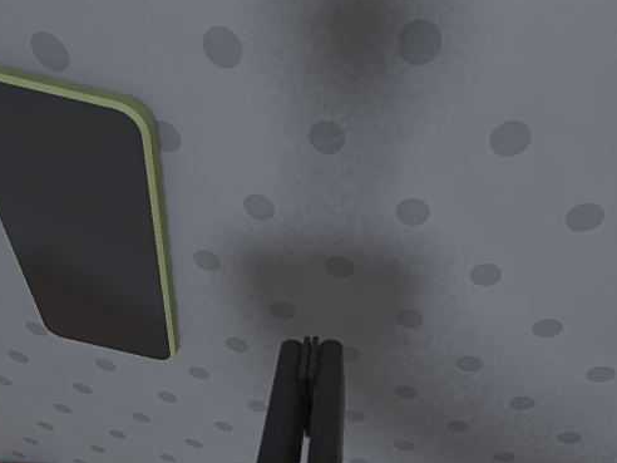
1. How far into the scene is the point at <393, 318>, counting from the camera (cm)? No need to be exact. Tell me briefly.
Roughly 21 cm from the viewpoint.
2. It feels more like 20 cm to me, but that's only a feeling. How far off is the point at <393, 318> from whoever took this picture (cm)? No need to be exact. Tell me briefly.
About 21 cm from the camera.
